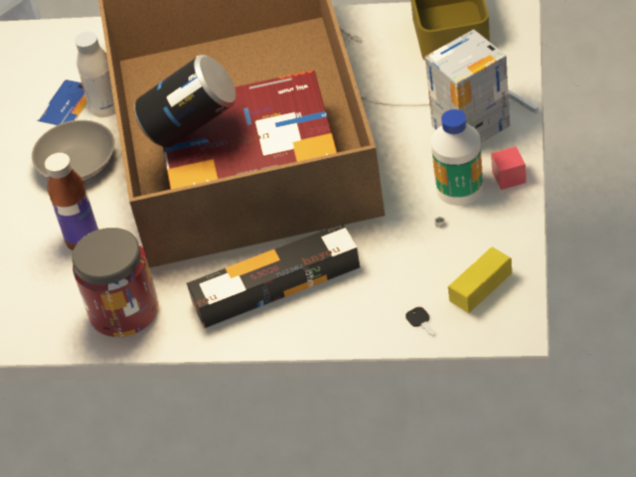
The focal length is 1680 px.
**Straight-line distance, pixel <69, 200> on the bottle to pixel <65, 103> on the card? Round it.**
~30 centimeters

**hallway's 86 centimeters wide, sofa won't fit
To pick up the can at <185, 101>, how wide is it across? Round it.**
~7 centimeters

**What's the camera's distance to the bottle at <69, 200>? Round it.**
~205 centimeters

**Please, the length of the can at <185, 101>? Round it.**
~13 centimeters

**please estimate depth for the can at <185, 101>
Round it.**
~204 centimeters

